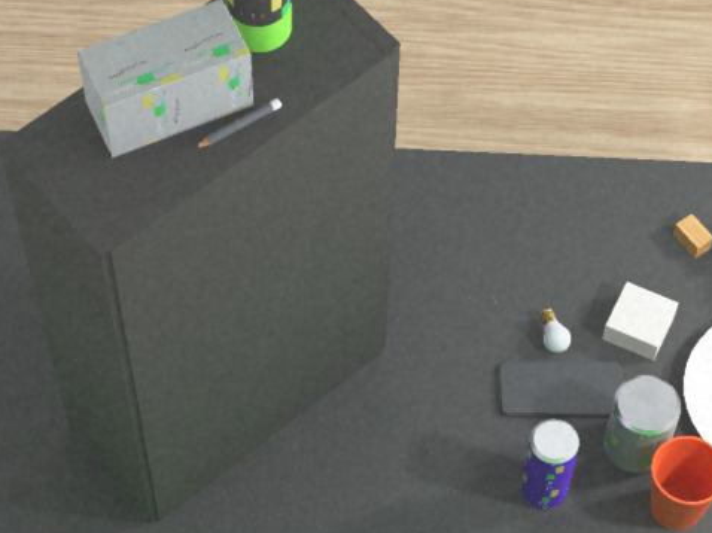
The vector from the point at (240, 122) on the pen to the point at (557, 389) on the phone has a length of 70 cm.
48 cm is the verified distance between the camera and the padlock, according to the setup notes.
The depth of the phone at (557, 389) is 252 cm.
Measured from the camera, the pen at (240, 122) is 197 cm away.
